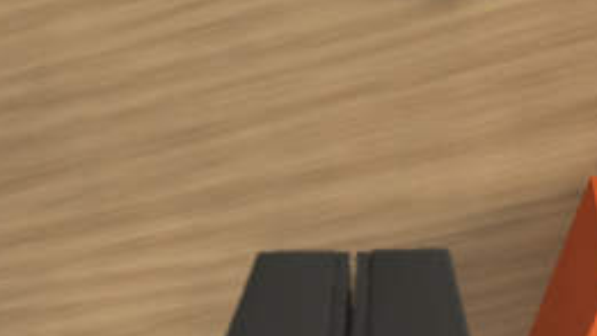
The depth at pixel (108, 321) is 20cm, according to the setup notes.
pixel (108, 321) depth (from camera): 20cm.
